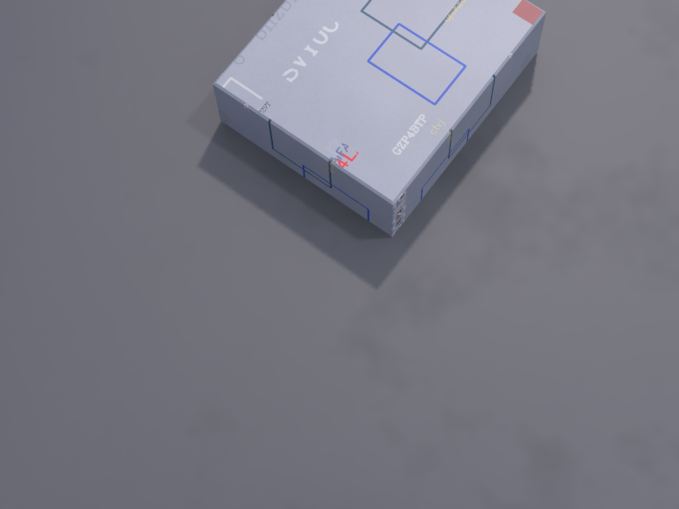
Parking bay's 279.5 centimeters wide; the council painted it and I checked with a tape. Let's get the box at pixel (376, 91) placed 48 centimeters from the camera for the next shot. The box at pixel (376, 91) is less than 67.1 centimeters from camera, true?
Yep
